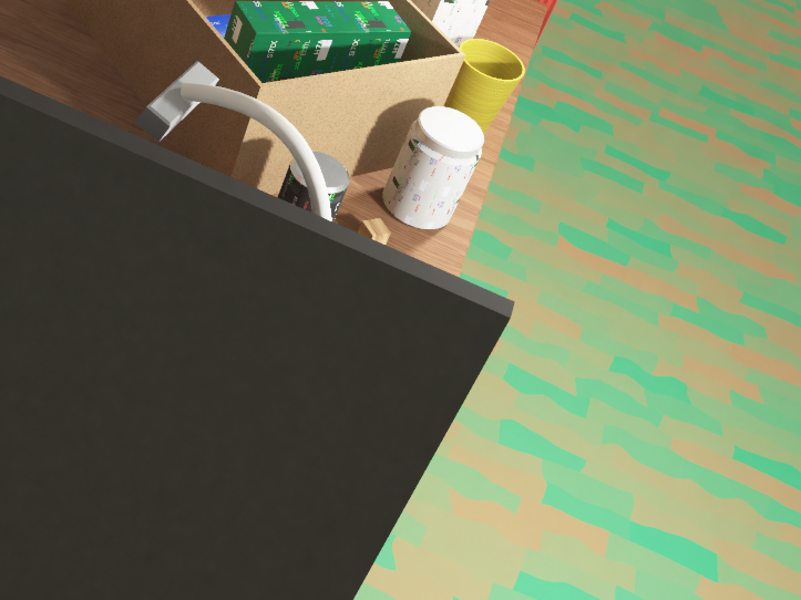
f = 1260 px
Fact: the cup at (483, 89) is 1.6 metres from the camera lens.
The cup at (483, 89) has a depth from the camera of 1.6 metres.
